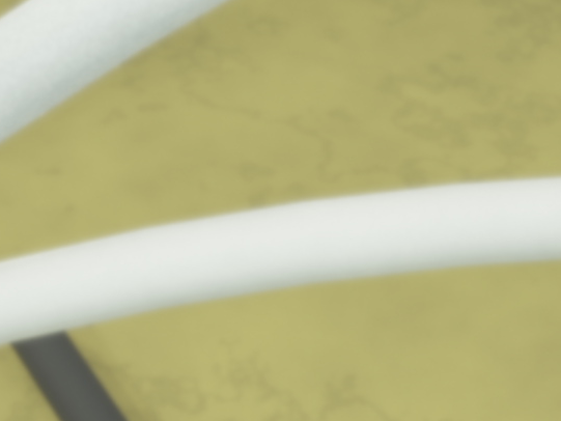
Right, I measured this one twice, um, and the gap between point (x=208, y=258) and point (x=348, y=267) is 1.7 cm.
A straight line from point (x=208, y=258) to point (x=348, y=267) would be 1.7 cm long.
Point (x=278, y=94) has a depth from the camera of 43.7 cm.
